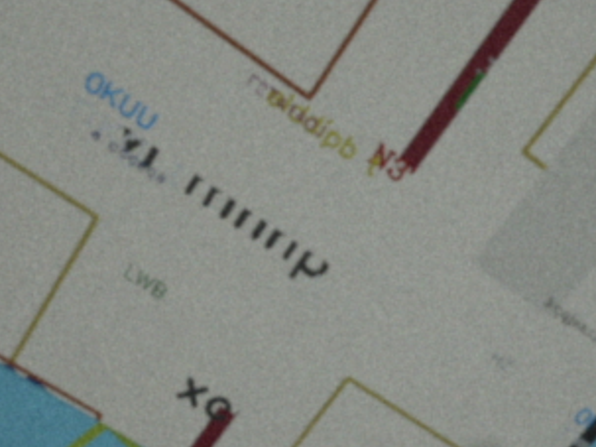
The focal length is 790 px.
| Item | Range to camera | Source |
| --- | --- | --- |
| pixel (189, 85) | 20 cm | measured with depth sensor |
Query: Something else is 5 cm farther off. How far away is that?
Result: 25 cm
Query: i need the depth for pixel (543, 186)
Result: 19 cm
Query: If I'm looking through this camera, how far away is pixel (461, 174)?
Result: 20 cm
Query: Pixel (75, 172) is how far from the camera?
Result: 21 cm
